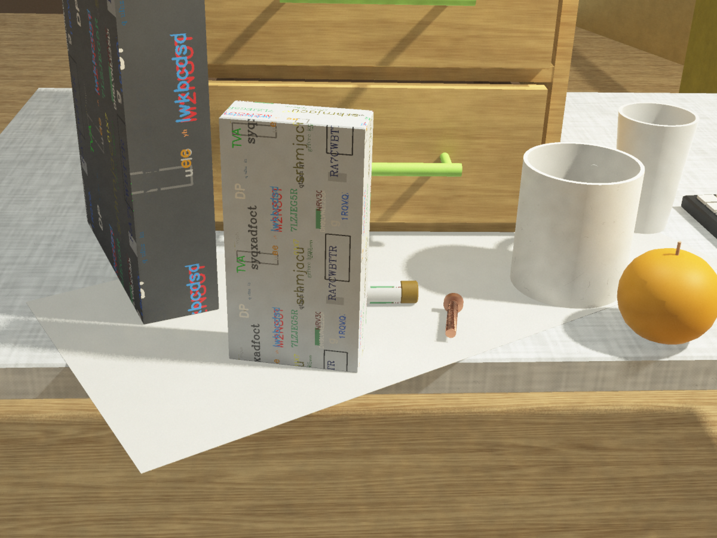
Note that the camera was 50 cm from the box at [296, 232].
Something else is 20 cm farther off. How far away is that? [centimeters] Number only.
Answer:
70
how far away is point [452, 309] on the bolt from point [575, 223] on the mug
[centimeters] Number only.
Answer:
9.3
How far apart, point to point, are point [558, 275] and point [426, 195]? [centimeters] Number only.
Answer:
12.7
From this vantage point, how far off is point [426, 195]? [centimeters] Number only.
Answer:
68.2
